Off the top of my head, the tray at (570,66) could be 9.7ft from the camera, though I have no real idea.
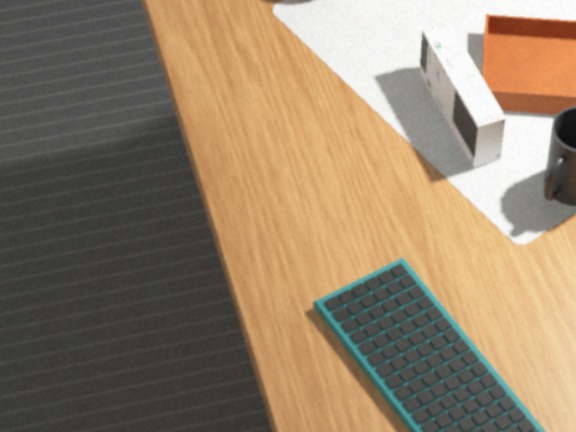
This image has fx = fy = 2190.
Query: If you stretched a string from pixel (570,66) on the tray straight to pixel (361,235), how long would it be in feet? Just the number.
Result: 1.3
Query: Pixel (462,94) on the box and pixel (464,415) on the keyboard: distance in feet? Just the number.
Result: 1.5
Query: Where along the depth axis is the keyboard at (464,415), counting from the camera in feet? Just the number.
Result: 8.3
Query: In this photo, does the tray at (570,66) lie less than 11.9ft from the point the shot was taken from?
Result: Yes
